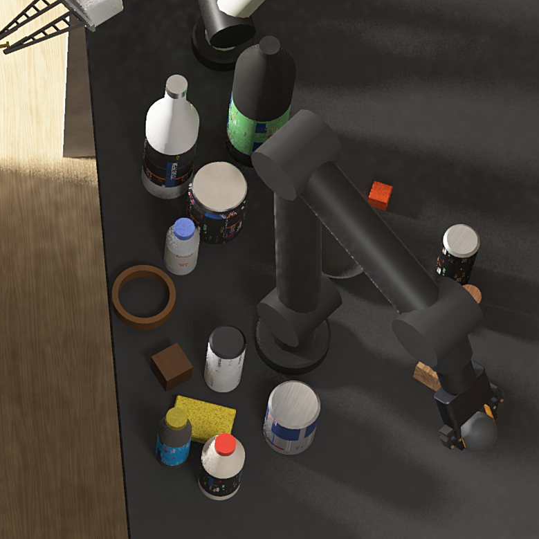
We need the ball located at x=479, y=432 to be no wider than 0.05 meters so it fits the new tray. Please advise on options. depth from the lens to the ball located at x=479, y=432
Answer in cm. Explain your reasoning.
True size: about 5.5 cm
Opposite edges: (464, 448), (492, 420)
Apparent size = sqrt((492 - 464)^2 + (448 - 420)^2) = 40 px
Focal length: about 3510 px
Depth = focal length * true size / apparent size = 3510 * 5.5 / 40 = 482.6 cm
